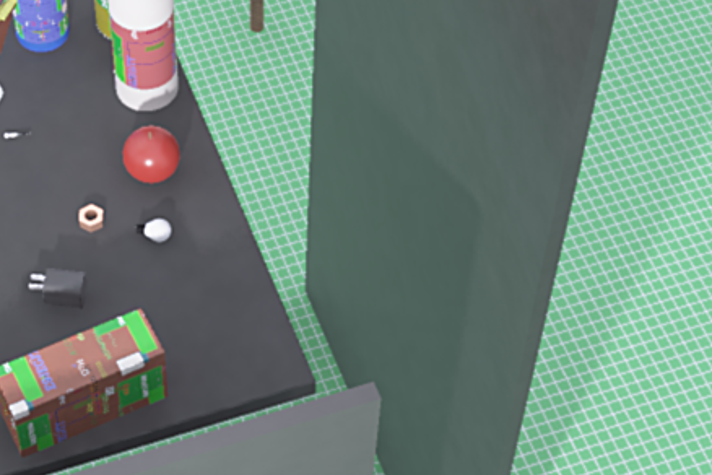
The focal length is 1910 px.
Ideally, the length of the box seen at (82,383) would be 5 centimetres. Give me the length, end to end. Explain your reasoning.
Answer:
Distance from the camera ≈ 199.9 cm
Edges: (4, 415), (161, 348)
Span in the image = sqrt((161 - 4)^2 + (415 - 348)^2) = 171 px
Real span = distance from the camera * span in the image / focal length = 199.9 * 171 / 1910 = 17.9 cm
